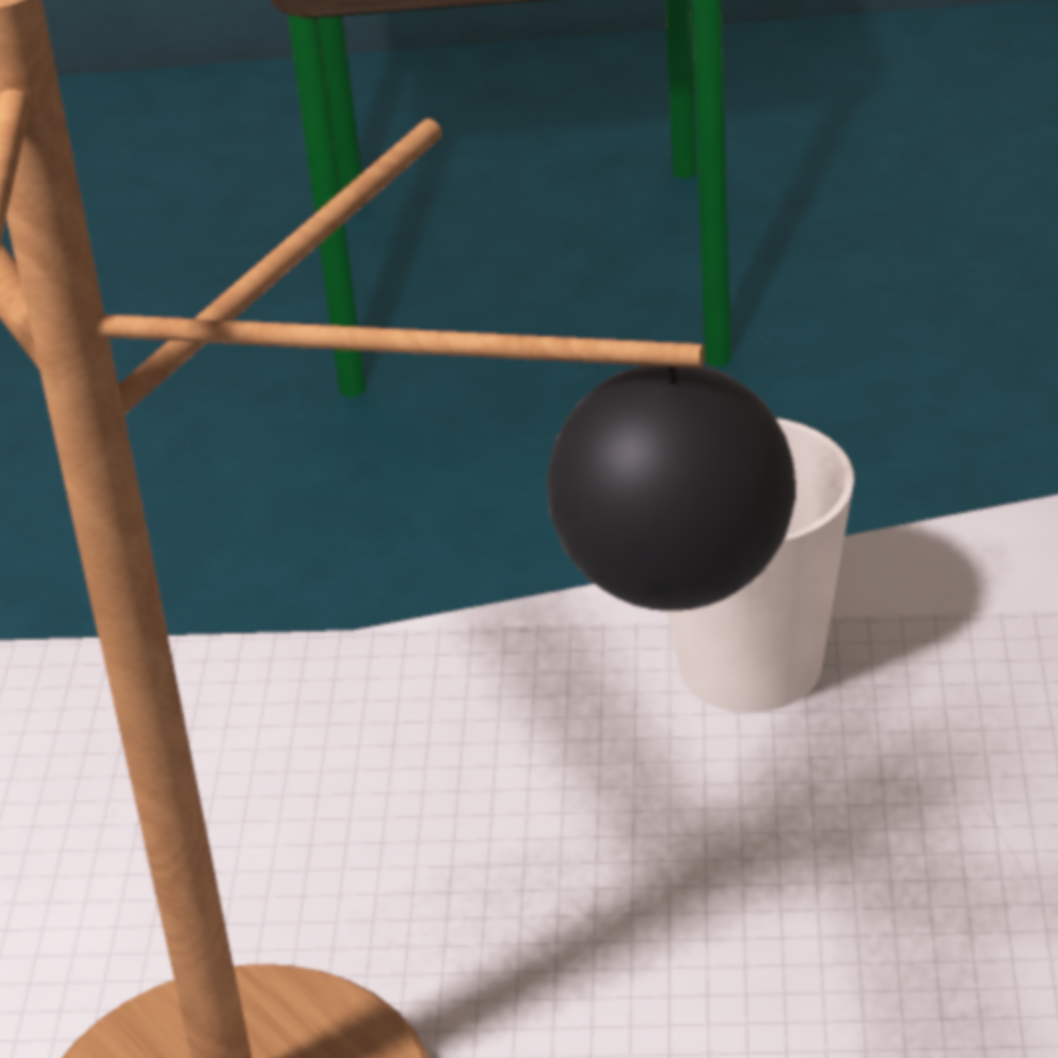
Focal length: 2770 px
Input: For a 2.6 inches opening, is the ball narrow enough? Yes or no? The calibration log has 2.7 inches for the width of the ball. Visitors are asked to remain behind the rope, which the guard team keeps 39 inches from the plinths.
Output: no
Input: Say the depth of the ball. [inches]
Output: The camera is 29.5 inches from the ball.
